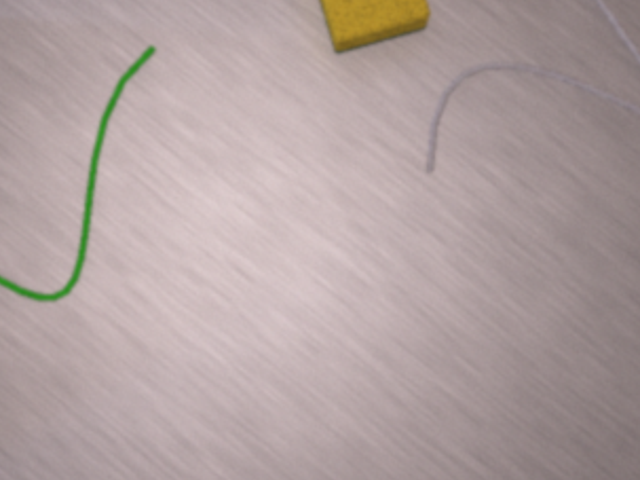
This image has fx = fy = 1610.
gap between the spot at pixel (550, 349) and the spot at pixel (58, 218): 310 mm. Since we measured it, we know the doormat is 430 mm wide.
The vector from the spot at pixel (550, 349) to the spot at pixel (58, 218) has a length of 310 mm.
